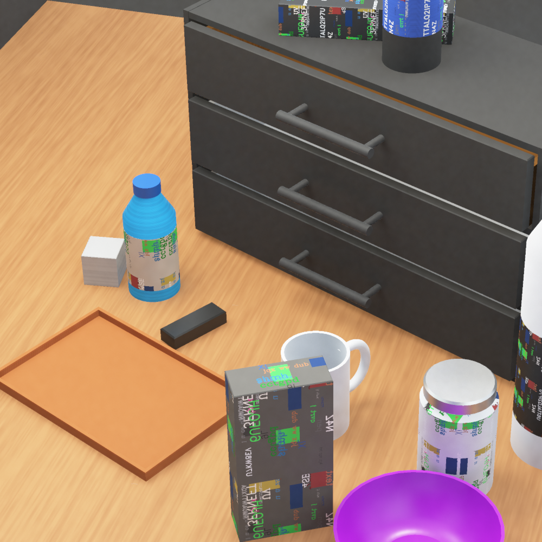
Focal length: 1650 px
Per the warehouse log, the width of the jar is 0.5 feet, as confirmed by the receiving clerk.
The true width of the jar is 0.5 feet.
